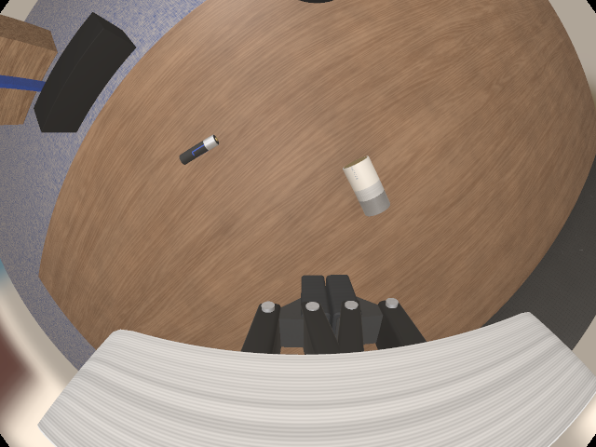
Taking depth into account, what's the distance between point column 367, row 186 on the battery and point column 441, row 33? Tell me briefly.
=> Looks like 27.6 cm.
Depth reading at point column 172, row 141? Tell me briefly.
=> Depth: 24.3 cm.
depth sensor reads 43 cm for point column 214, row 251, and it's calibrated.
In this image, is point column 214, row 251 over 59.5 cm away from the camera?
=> No
